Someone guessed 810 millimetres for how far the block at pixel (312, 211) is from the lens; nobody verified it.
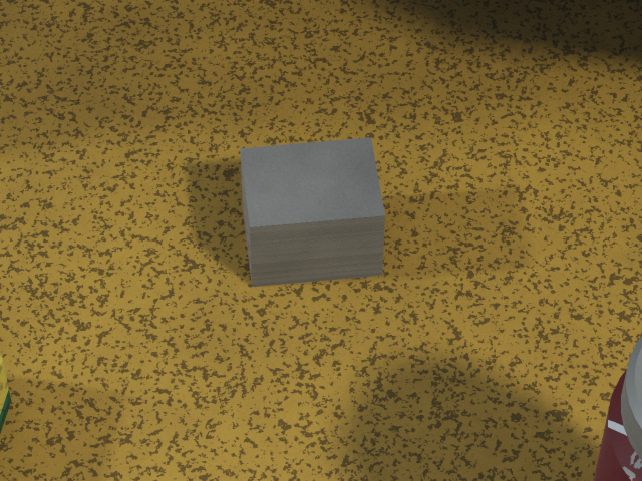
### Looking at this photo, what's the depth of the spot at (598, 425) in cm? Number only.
64.4

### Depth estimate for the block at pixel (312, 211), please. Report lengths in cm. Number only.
65.9

